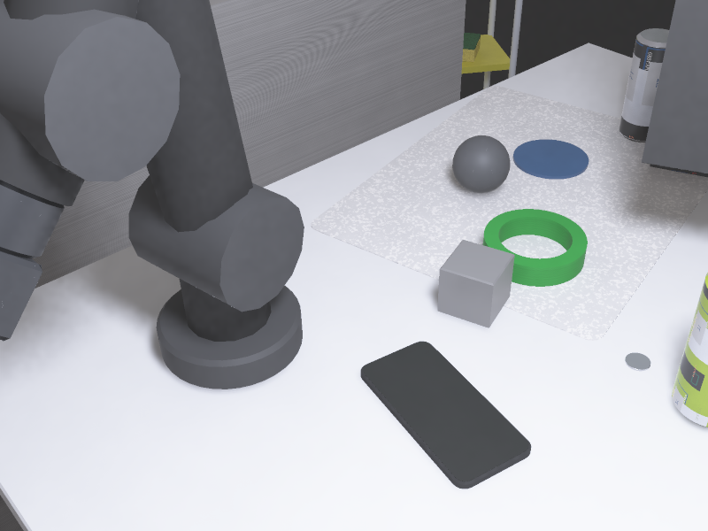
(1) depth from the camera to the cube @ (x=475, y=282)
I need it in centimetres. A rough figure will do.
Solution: 78
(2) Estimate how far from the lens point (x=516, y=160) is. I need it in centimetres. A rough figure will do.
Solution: 105
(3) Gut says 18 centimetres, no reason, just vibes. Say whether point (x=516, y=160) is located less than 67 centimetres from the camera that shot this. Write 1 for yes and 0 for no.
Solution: 0
